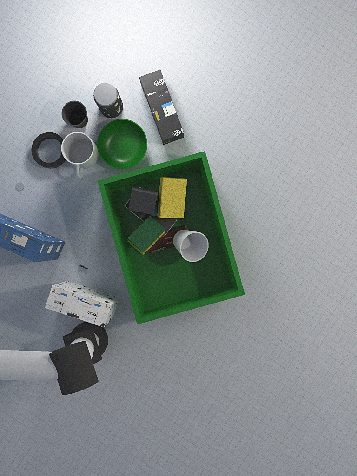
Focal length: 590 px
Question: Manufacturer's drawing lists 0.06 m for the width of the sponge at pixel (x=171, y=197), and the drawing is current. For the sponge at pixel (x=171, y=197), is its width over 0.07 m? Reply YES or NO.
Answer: NO.

